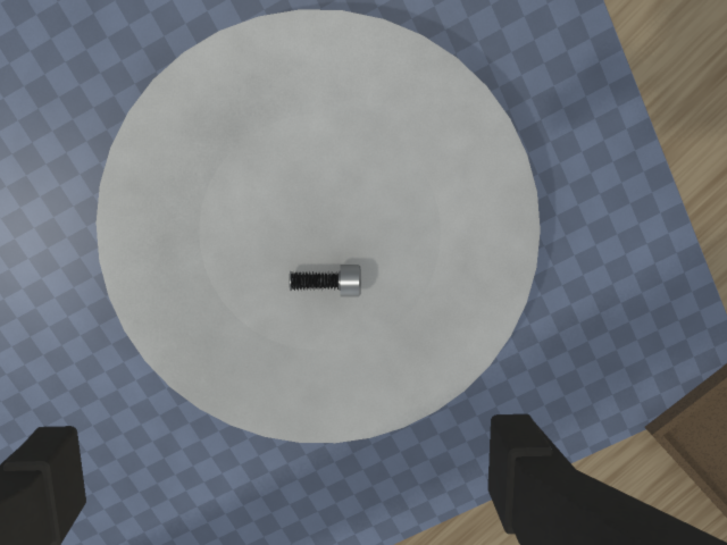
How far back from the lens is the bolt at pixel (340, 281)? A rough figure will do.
around 37 cm
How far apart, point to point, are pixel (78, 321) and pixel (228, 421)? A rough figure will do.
around 11 cm
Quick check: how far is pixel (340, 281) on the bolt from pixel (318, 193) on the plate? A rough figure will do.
around 5 cm
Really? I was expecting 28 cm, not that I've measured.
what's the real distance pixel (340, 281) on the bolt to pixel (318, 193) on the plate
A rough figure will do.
around 5 cm
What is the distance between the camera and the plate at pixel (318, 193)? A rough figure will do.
around 37 cm
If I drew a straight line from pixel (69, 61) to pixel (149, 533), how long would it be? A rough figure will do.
around 30 cm
